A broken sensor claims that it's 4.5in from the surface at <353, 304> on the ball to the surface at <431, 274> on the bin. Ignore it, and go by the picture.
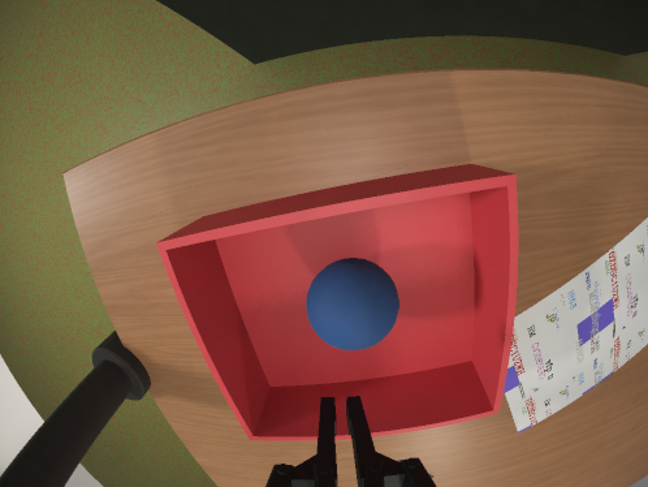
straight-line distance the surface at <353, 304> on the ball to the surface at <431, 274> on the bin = 3.5in
